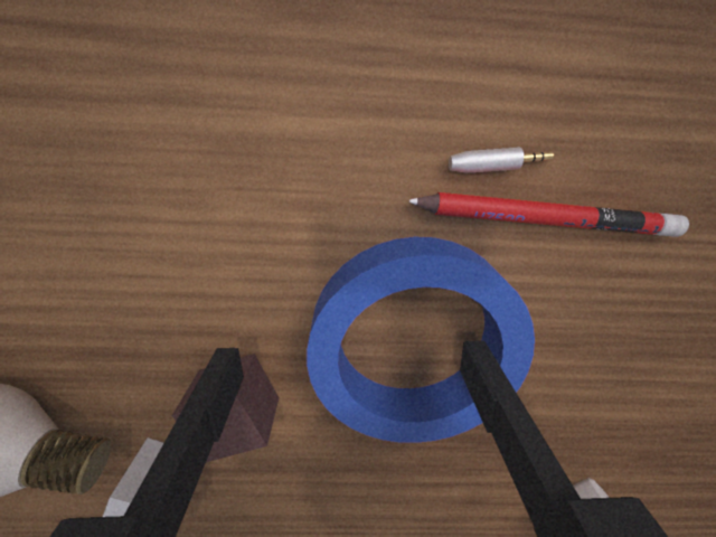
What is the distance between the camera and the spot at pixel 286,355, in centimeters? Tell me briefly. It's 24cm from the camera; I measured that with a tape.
24cm from the camera.
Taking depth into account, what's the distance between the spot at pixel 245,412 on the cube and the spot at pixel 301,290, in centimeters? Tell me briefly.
Straight line: 8cm.
